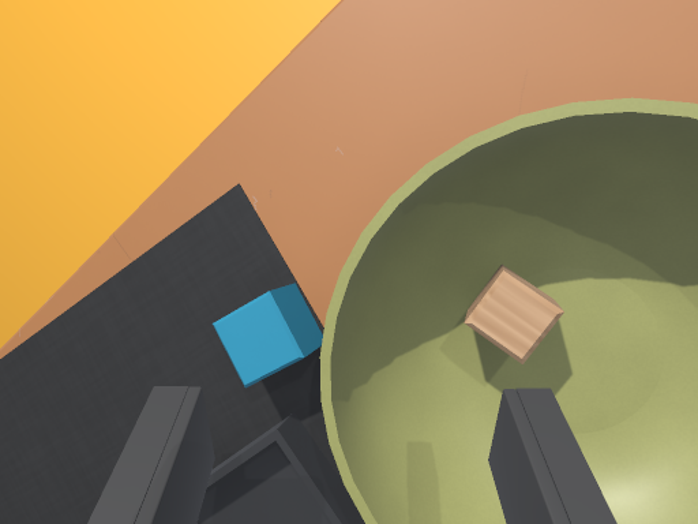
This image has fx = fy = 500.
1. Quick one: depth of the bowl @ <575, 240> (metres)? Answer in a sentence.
The range from the camera to the bowl @ <575, 240> is 0.156 m.
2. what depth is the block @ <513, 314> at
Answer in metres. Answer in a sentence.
Along the camera's viewing axis, the block @ <513, 314> is 0.138 m out.
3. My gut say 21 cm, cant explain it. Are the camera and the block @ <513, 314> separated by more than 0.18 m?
No.
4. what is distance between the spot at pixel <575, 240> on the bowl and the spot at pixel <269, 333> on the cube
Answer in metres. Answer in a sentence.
A string stretched from the spot at pixel <575, 240> on the bowl to the spot at pixel <269, 333> on the cube would measure 0.102 m.
